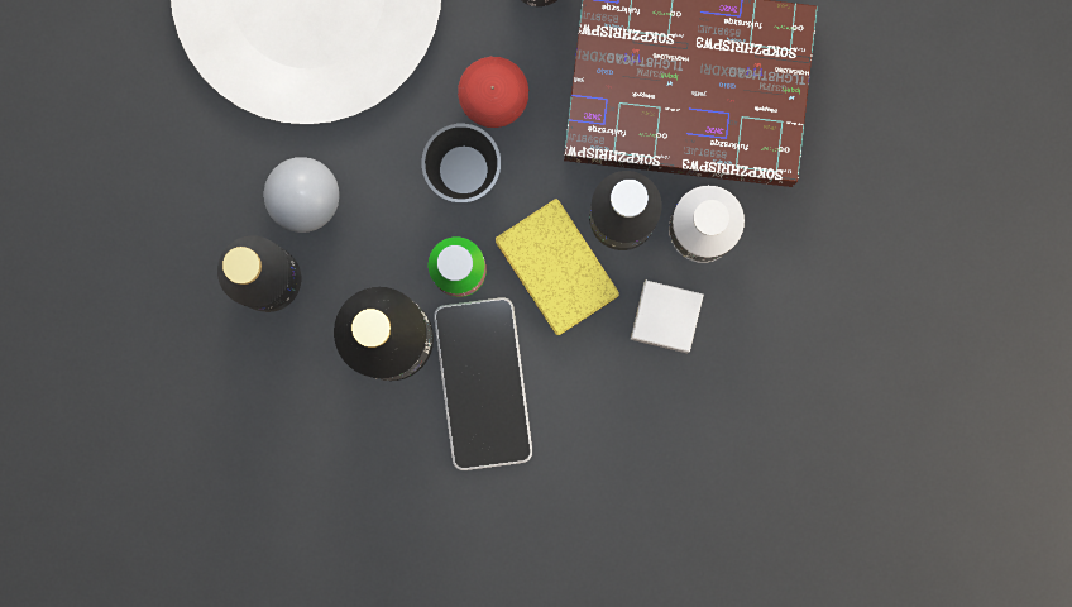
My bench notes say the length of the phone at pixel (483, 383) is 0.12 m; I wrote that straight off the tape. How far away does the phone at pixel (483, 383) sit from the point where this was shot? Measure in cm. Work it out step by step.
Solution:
Physical span ≈ 12.0 cm (your figure)
Endpoints: (472, 301), (493, 465)
Span in pixels = √((493 - 472)² + (465 - 301)²) = 165 px
Focal length ≈ 2970 px
Distance from the camera = focal length × physical span / span in pixels = 2970 × 12.0 / 165 = 216.0 cm
